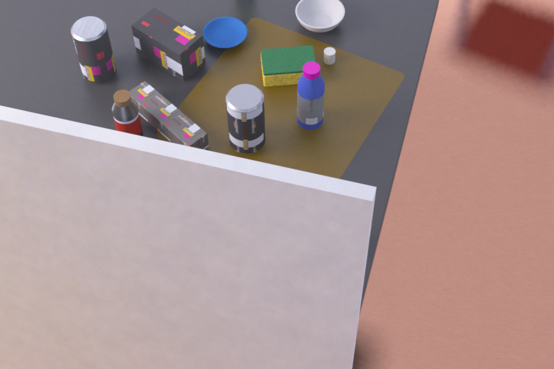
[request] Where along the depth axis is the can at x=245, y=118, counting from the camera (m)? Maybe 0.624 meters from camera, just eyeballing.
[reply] 1.509
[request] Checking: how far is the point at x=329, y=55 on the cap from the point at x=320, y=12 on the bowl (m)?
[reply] 0.144
